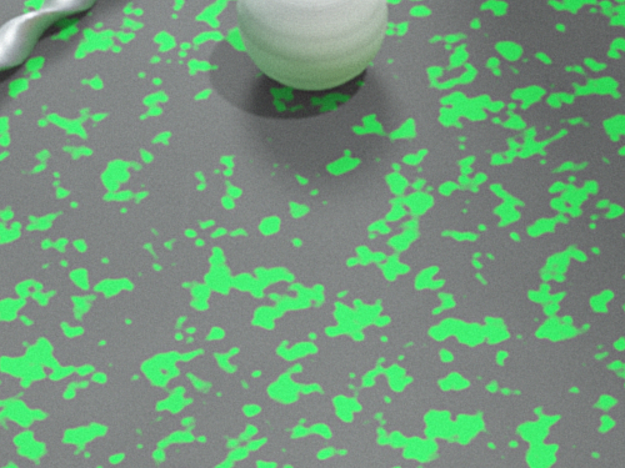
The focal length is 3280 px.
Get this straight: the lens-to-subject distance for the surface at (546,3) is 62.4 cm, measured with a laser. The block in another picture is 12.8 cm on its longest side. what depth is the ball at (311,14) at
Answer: 58.8 cm
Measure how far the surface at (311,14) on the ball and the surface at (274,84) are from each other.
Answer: 2.5 cm
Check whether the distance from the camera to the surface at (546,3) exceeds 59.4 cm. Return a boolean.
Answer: true
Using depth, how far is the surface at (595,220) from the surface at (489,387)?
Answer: 4.4 cm
